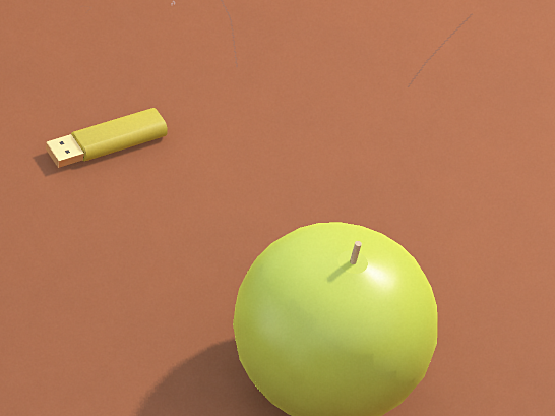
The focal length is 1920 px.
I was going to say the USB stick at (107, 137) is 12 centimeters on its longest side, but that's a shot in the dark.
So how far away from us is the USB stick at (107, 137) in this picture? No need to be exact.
Looks like 81 centimeters.

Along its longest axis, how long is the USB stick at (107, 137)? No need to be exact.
I'd say 5 centimeters.

